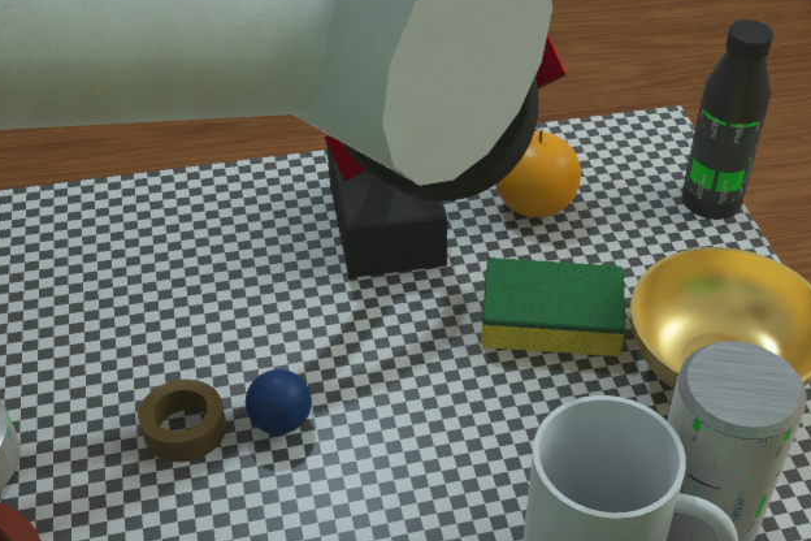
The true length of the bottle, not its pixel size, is 0.152 m.
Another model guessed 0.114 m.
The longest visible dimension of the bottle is 0.152 m.
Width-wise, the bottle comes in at 0.045 m.
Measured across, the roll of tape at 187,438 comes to 0.048 m.
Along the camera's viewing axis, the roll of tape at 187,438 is 0.654 m out.
